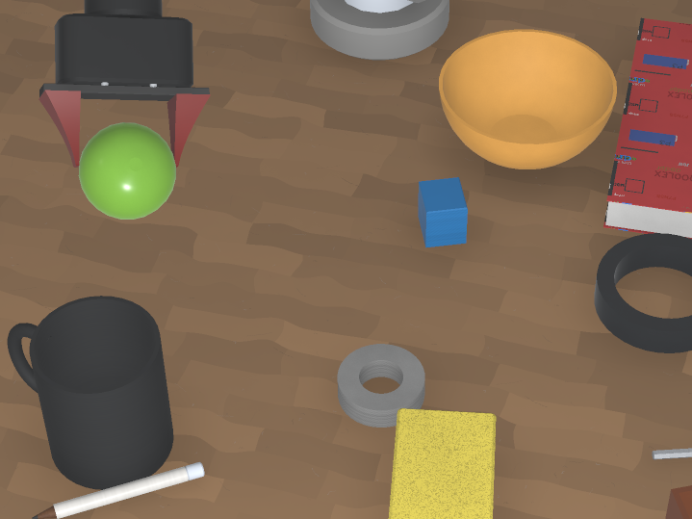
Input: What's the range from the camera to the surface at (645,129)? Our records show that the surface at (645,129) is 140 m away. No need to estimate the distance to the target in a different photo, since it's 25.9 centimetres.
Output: That 140 m doesn't fit this picture. I'd estimate 143.9 centimetres.
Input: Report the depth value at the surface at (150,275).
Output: 137.5 centimetres
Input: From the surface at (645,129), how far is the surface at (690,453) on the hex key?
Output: 31.3 centimetres
